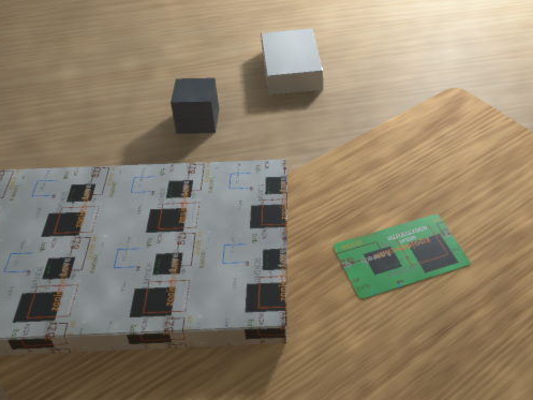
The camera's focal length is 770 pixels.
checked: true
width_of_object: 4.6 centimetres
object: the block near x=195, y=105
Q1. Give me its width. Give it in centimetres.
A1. 4.6

